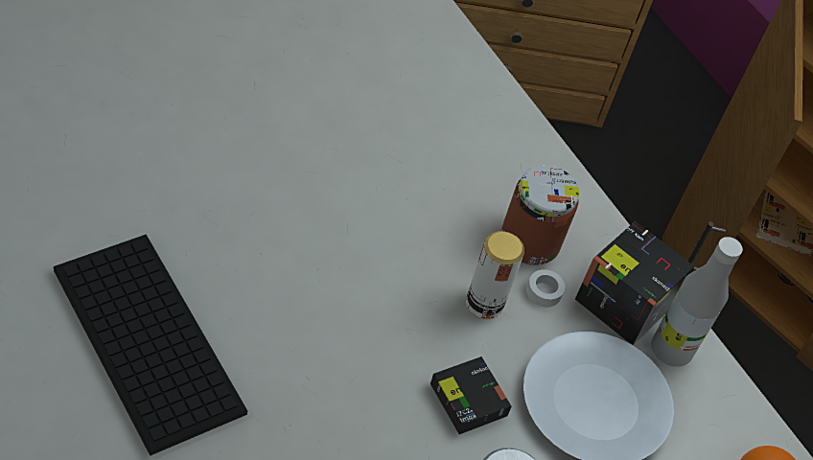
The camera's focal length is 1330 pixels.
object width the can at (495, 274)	0.05 m
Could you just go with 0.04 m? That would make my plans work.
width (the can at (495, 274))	0.05 m
